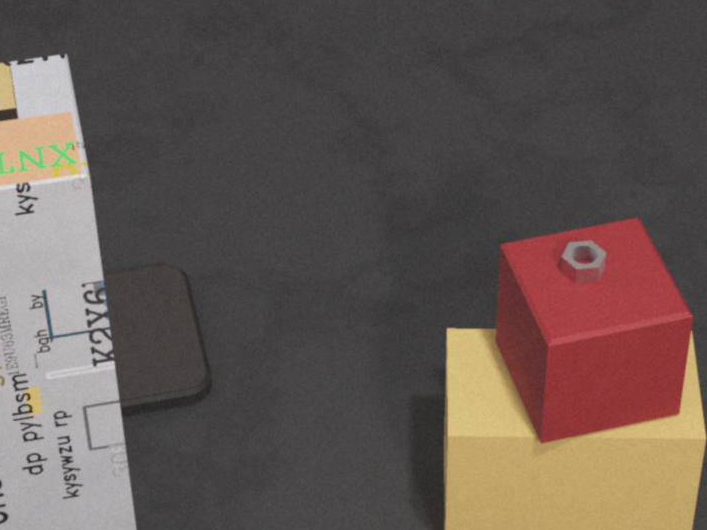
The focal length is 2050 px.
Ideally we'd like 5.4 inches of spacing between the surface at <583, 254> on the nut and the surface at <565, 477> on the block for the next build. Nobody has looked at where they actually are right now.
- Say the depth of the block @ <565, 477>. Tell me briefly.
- Looks like 27.6 inches.
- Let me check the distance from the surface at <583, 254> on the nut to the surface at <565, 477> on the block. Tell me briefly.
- 3.2 inches or so.
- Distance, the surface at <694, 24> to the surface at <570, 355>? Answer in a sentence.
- I'd say 13.5 inches.
